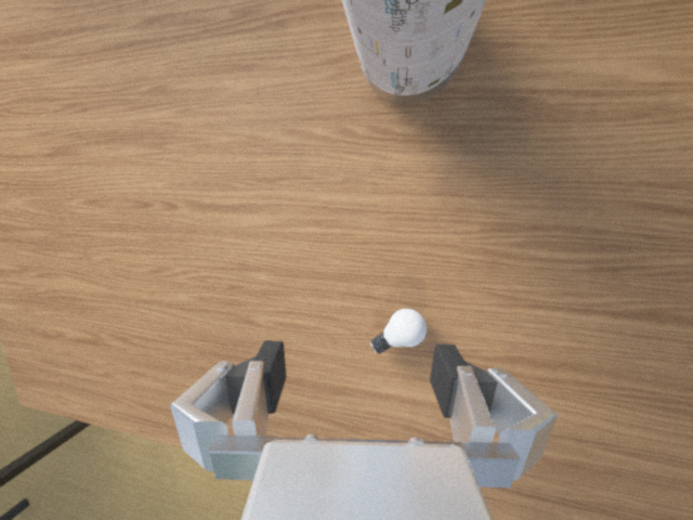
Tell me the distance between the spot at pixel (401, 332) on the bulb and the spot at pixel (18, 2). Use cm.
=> Roughly 43.3 cm.
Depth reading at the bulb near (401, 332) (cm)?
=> Roughly 17.8 cm.
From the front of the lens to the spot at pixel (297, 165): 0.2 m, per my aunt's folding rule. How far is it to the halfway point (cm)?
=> 10 cm.
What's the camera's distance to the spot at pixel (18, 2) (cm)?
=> Roughly 22.4 cm.
